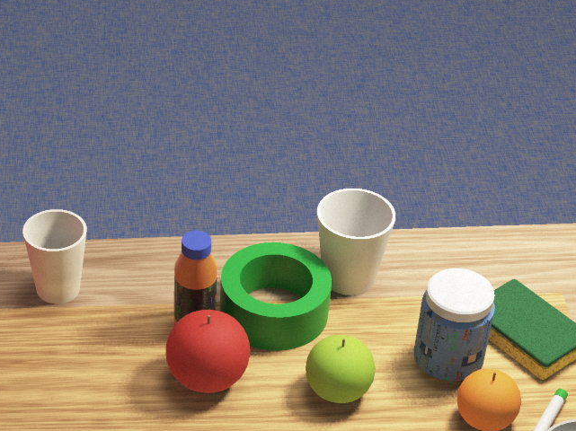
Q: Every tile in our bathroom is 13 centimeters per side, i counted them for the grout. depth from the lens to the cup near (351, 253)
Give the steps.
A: Real size ≈ 7.0 cm
Opposite edges: (320, 241), (387, 241)
Size in the image = 387 - 320 = 67 px
Focal length ≈ 1520 px
Distance from the camera = focal length · real size / size in the image = 1520 · 7.0 / 67 = 158.8 cm
